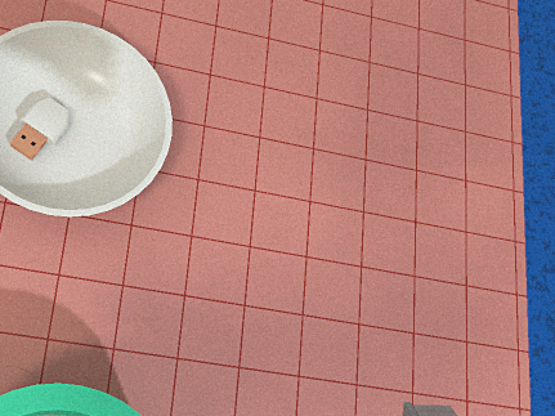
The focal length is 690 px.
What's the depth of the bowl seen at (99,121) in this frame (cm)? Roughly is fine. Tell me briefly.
It's roughly 32 centimeters from the lens.

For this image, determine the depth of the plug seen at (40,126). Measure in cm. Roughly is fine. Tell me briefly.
Its depth is about 30 centimeters.

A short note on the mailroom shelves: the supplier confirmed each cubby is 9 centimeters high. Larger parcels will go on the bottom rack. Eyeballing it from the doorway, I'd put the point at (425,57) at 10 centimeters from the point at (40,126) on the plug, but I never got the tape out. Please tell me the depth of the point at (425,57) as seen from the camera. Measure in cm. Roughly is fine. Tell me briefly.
About 41 centimeters from the camera.

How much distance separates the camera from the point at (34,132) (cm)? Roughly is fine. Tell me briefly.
Around 30 centimeters.

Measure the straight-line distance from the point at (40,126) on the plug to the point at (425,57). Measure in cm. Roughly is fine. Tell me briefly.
Around 22 centimeters, point to point.

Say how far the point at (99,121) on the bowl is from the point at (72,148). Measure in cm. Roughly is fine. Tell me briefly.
Around 2 centimeters, point to point.

